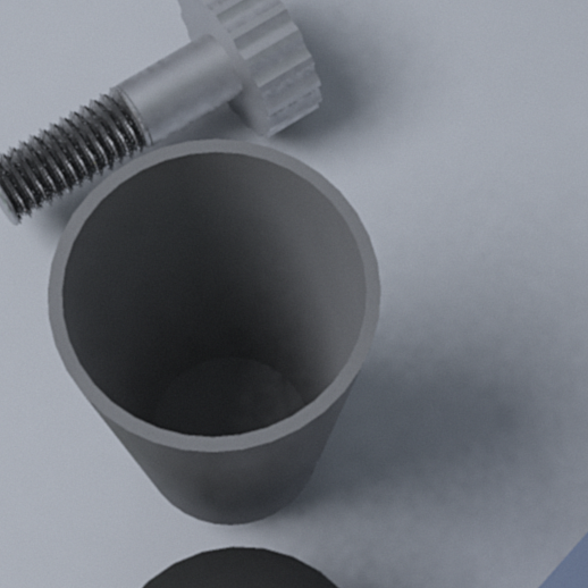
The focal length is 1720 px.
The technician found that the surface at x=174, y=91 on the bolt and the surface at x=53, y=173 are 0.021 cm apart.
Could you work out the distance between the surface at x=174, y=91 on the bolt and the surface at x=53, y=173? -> That 0.021 cm doesn't fit this picture. I'd estimate 3.9 cm.
